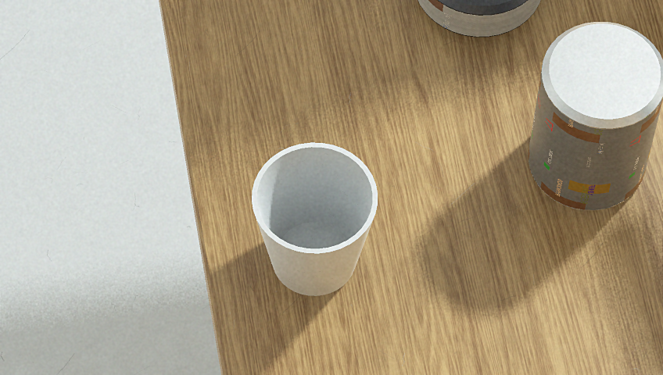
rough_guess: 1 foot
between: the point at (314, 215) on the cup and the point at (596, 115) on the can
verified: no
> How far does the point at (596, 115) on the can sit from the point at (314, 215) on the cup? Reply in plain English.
It's about 0.6 feet.
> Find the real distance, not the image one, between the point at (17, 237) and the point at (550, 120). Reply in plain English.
Just about 3.1 feet.
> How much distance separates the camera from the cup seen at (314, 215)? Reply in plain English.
Depth: 5.2 feet.
